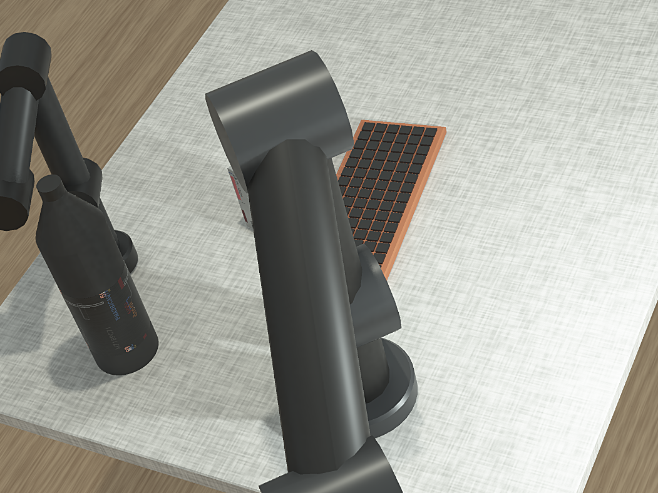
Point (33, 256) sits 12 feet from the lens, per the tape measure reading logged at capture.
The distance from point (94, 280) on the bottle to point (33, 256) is 6 feet.
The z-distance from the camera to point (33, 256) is 12 feet.
